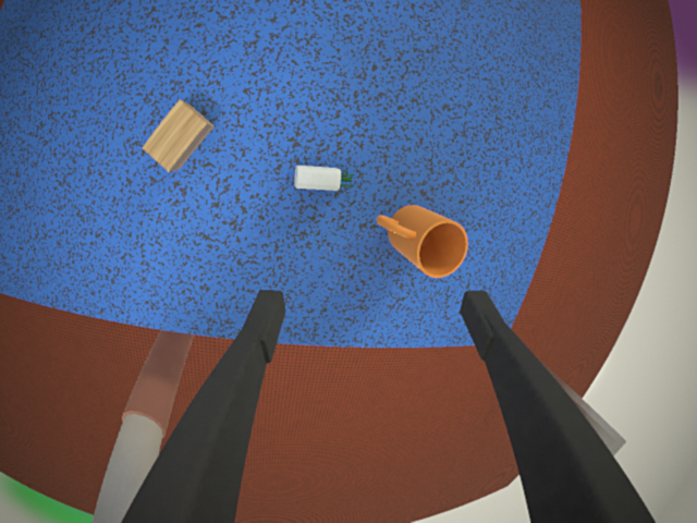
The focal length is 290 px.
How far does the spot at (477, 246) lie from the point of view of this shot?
0.434 m.

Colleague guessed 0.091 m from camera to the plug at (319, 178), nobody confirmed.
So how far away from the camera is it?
0.304 m.

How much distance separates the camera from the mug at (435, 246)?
0.382 m.

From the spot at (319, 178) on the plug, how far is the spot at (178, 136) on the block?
0.159 m.

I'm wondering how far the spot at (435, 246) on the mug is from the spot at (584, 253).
2.283 m.

